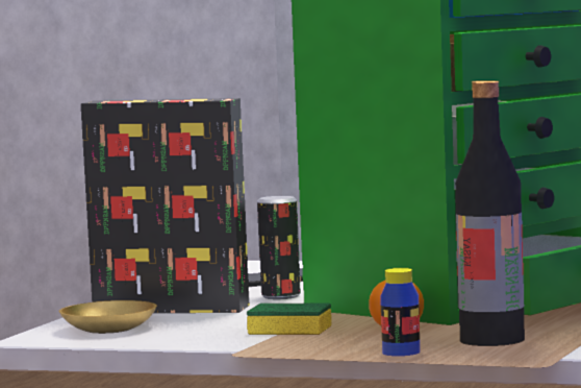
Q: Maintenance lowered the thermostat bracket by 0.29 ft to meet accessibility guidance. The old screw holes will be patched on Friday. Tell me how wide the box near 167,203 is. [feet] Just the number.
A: 0.7
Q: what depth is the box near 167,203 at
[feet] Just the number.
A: 8.6
